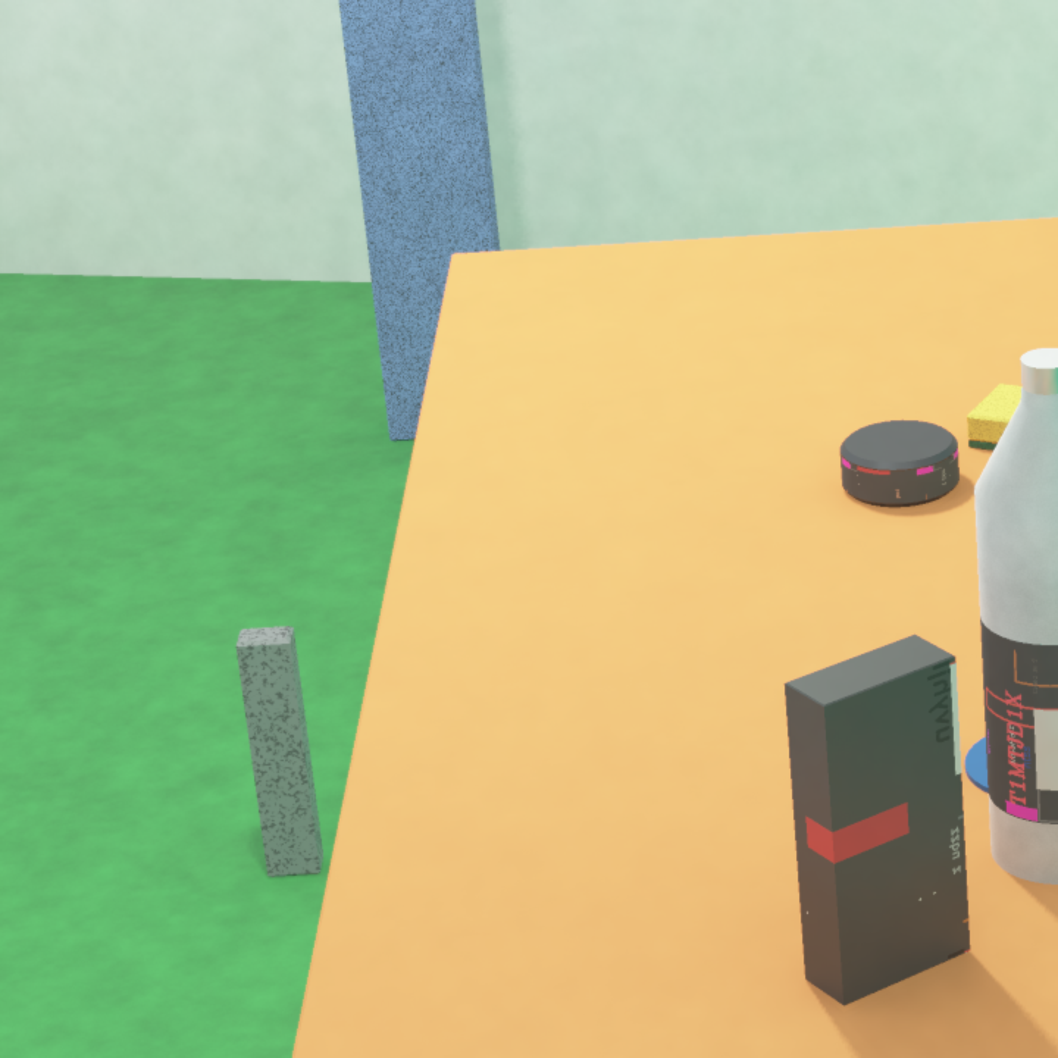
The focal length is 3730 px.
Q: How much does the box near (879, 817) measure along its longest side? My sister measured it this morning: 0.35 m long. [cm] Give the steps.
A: Physical span ≈ 35.0 cm, as given
Answer: 35.0 cm
